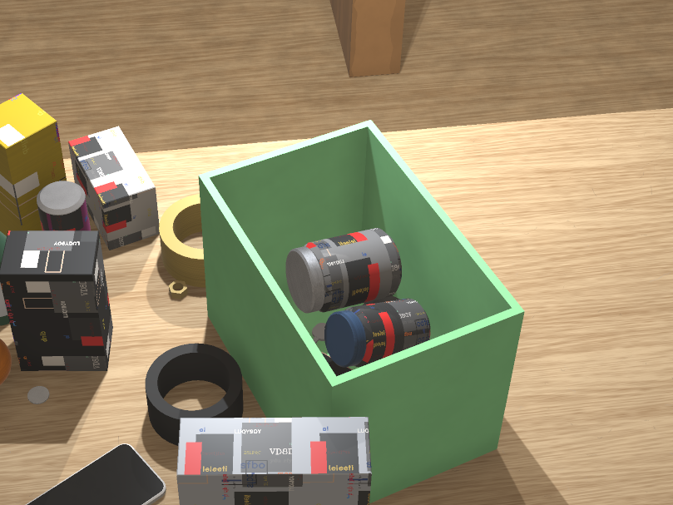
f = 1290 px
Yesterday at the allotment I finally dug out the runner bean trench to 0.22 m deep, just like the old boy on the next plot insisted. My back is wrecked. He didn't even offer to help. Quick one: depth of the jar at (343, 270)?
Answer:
Around 1.31 m.
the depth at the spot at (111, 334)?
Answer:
Close to 1.44 m.
